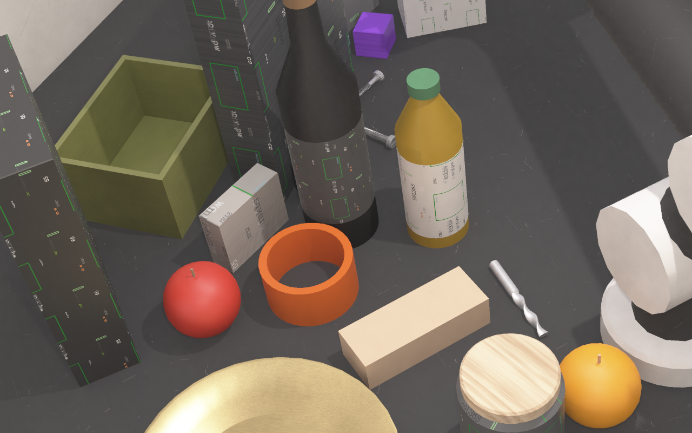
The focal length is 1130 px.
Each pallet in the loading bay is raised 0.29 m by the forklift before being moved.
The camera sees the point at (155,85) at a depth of 1.297 m.
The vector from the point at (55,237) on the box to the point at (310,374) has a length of 0.26 m.
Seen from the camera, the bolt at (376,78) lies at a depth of 1.325 m.
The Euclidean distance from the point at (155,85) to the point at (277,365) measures 0.414 m.
